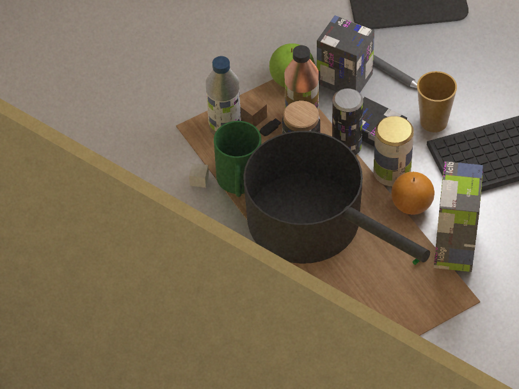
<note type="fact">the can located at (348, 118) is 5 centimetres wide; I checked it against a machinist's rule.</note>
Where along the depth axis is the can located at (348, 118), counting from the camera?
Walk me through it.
True size = 5.0 cm (from the question)
Edges: (332, 121), (361, 122)
Apparent size = √((361 - 332)² + (122 - 121)²) = 29 px
Focal length ≈ 1720 px
Depth = focal length × true size / apparent size = 1720 × 5.0 / 29 = 296.6 cm
